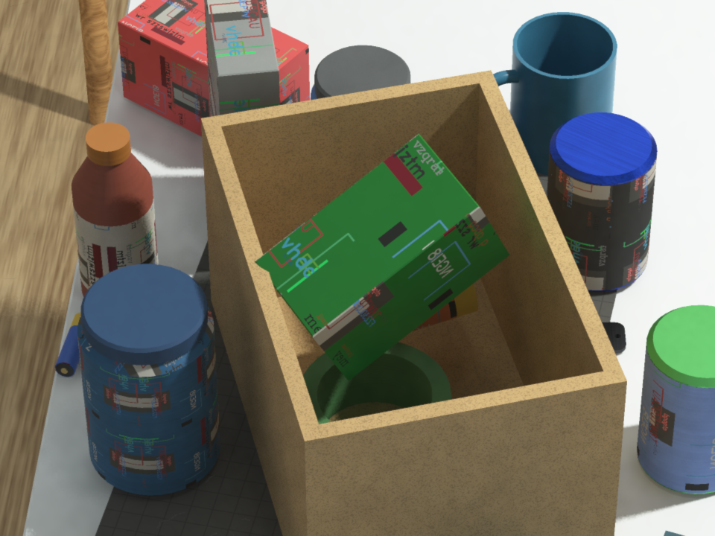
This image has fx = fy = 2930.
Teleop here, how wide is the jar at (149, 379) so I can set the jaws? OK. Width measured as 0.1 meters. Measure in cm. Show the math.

Real size ≈ 10.0 cm, as given
No estimate is needed, so the answer is 10.0 cm.
